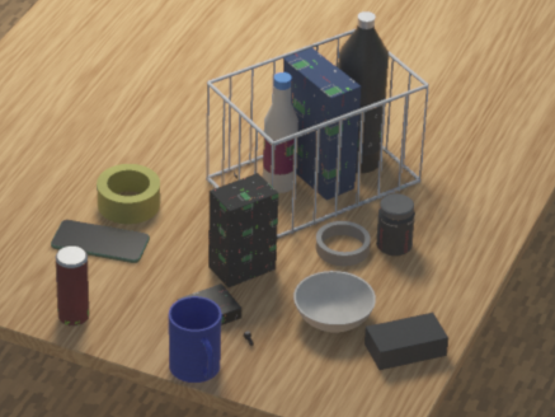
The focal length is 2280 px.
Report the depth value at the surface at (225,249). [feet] It's about 12.5 feet away.
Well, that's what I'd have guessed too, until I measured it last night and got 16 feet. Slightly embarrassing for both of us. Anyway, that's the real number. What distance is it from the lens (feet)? I'll go with the given 16 feet.
